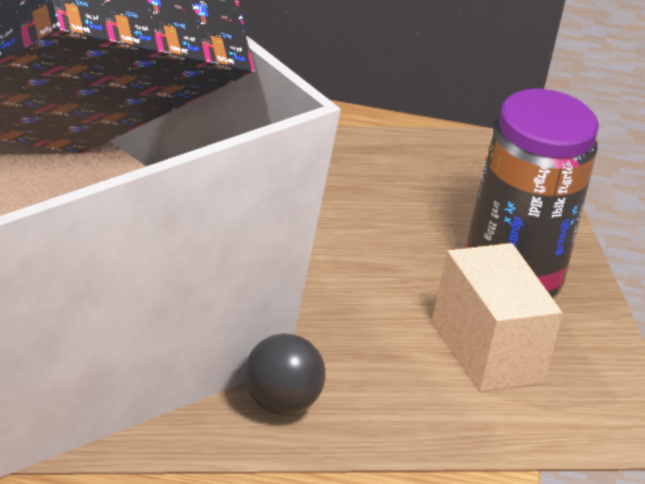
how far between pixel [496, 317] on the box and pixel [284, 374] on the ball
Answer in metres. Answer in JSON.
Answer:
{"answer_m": 0.17}
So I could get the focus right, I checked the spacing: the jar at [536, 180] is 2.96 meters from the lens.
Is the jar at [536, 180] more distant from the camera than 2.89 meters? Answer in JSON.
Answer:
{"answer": true}
